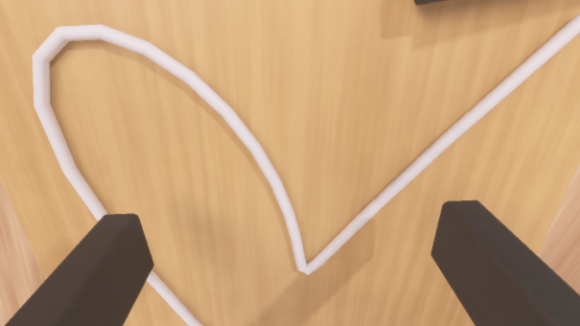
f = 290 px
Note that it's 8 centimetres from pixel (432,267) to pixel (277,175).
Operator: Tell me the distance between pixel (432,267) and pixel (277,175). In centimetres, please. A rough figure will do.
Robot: 8 centimetres
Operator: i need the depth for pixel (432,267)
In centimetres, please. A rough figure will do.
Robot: 13 centimetres
